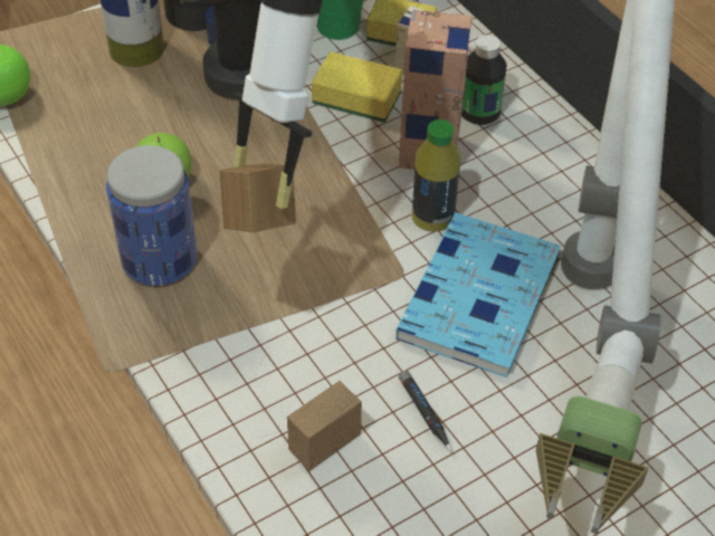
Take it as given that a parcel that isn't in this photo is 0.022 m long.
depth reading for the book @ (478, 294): 1.42 m.
